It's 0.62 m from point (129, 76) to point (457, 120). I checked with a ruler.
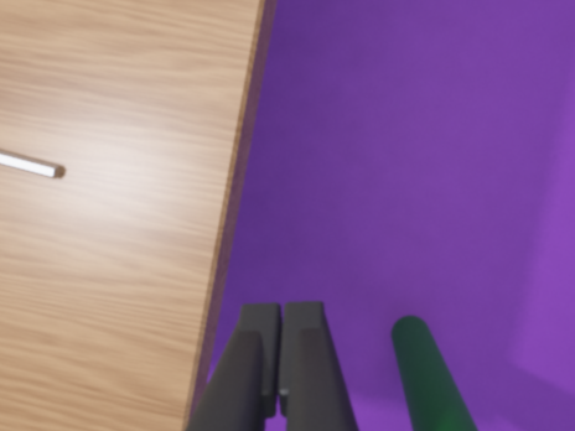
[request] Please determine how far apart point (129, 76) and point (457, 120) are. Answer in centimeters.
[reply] 62 cm
